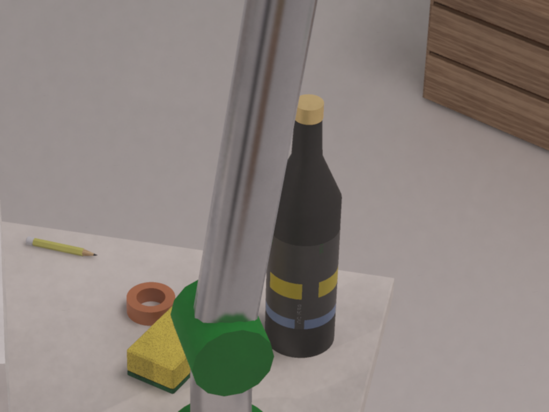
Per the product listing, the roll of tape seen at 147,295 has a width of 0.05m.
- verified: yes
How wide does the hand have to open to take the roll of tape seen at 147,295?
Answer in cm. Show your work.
Actual size ≈ 5.0 cm (your figure)
There's nothing to calculate: the width is 5.0 cm.
